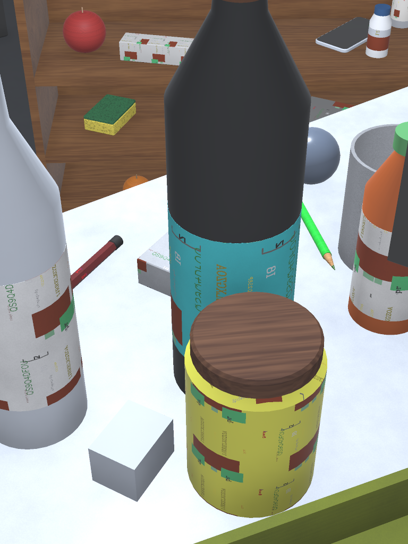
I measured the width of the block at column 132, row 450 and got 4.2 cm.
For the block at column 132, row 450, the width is 4.2 cm.
